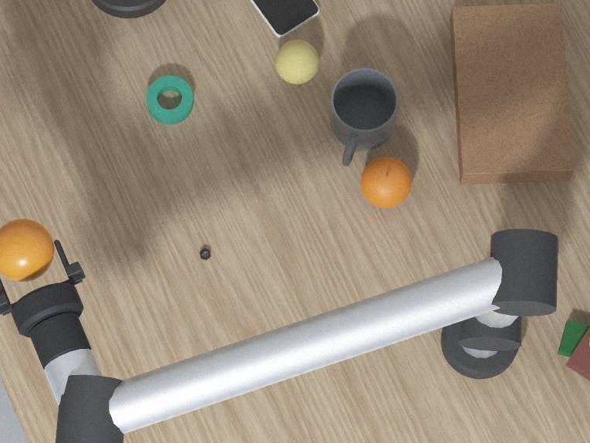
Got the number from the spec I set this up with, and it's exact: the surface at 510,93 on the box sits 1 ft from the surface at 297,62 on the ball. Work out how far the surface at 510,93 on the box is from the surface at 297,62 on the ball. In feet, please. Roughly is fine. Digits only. 1
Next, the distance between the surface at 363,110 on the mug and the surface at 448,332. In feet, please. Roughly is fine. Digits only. 1
